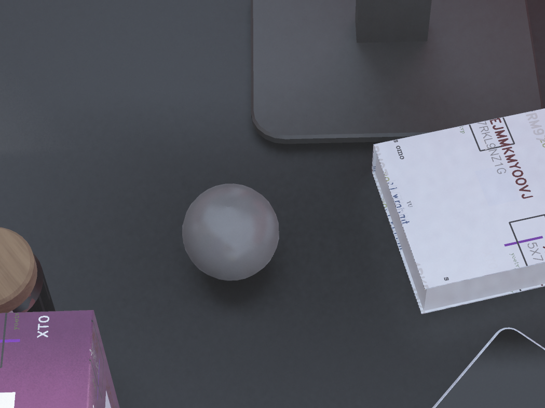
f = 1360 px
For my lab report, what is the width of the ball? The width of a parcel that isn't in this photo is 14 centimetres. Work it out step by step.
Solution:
Distance ≈ 92.2 cm
Opposite edges: (196, 266), (264, 198)
Apparent size = sqrt((264 - 196)^2 + (266 - 198)^2) = 96 px
Real size = distance * apparent size / focal length = 92.2 * 96 / 1360 = 6.5 cm
